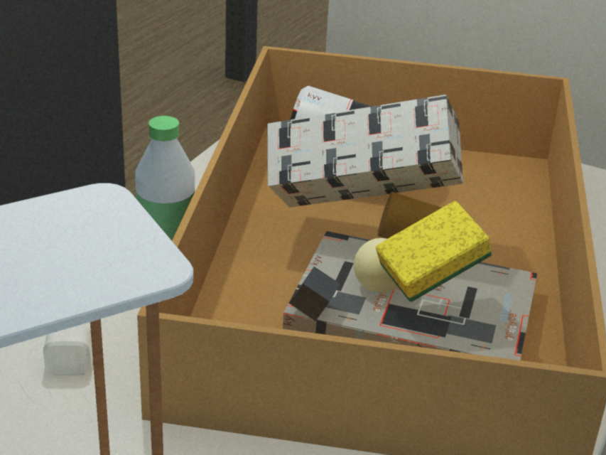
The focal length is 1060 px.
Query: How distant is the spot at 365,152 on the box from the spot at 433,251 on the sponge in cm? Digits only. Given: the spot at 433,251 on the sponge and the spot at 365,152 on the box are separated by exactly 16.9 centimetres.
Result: 16.9
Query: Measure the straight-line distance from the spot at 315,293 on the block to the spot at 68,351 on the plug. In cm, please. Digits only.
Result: 27.8
